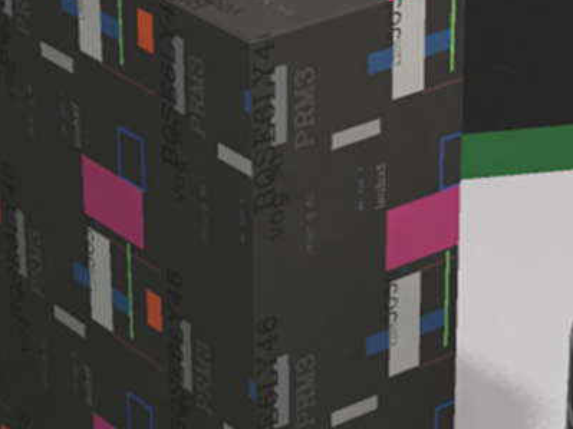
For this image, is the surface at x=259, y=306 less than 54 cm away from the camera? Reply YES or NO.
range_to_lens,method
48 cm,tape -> YES
